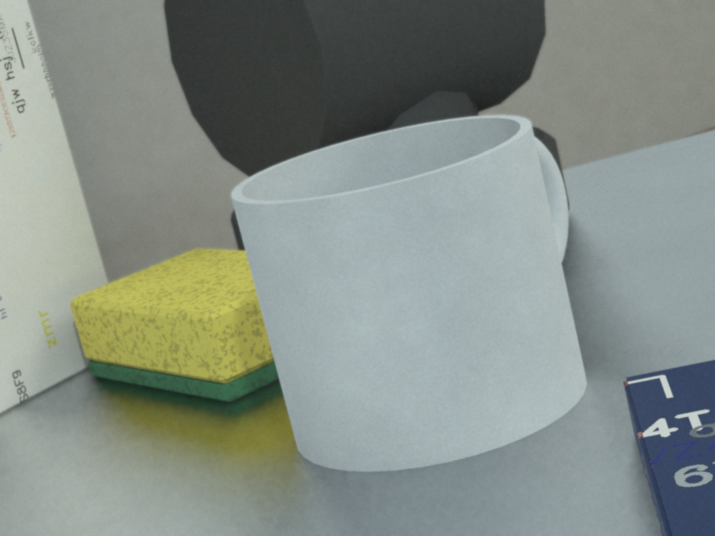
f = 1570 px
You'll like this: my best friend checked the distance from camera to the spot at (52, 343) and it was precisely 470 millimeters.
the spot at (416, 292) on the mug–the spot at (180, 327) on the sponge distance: 109 millimeters
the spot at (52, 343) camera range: 470 millimeters
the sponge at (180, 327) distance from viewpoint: 418 millimeters
